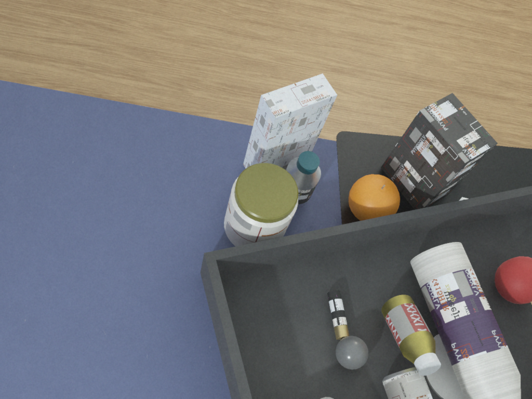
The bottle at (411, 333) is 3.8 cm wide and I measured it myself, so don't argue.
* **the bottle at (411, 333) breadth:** 3.8 cm.
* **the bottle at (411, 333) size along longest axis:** 9.3 cm.
